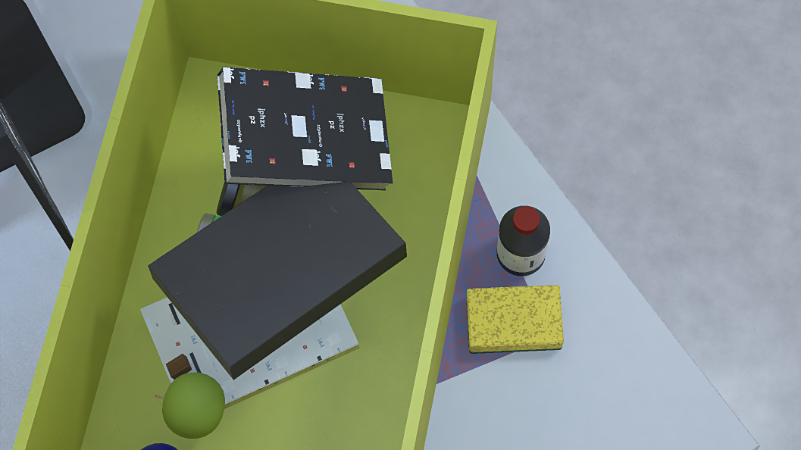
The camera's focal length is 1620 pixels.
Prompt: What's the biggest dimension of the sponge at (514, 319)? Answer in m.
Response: 0.11

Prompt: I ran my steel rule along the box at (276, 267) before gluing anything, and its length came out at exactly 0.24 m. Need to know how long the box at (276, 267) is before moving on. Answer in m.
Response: 0.24

